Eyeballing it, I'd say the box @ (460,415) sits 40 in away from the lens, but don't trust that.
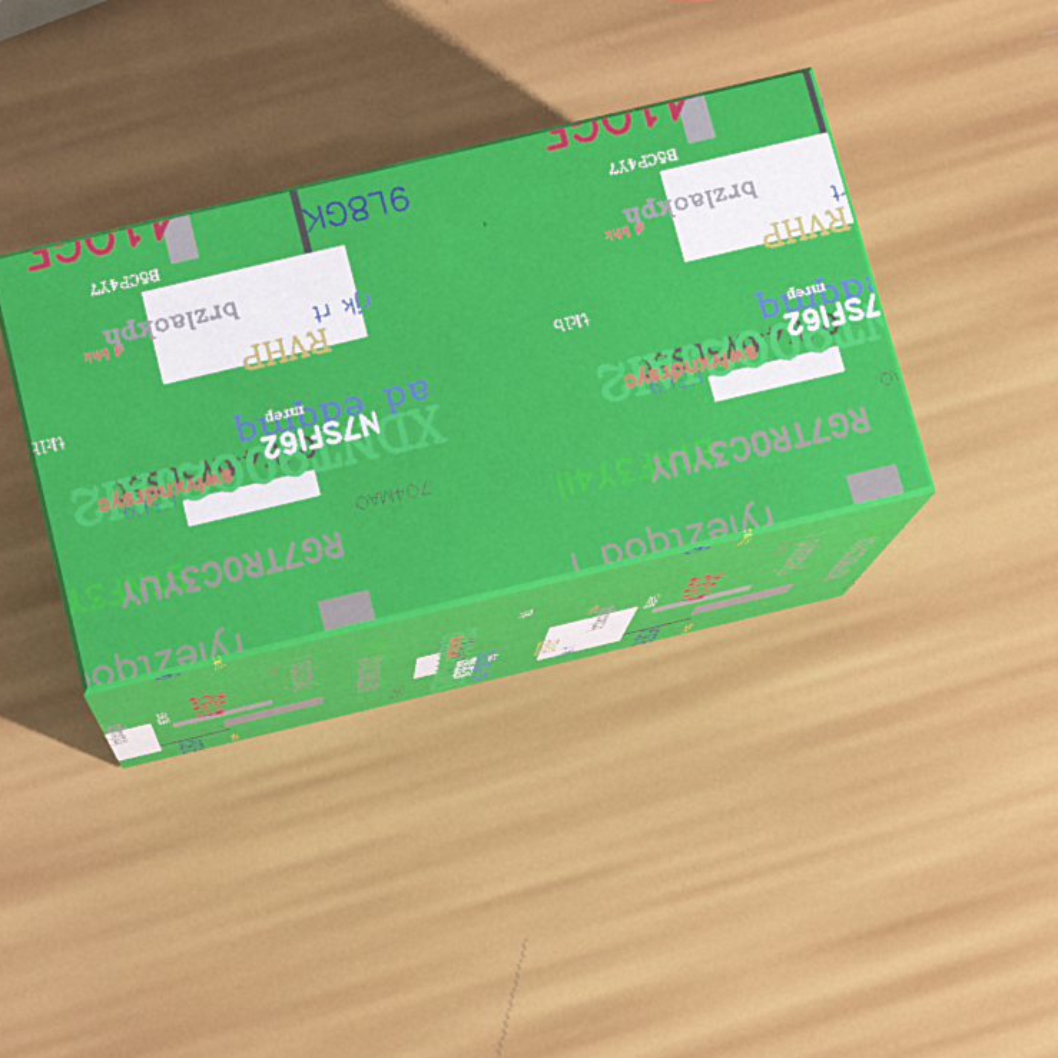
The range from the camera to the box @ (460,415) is 16 in.
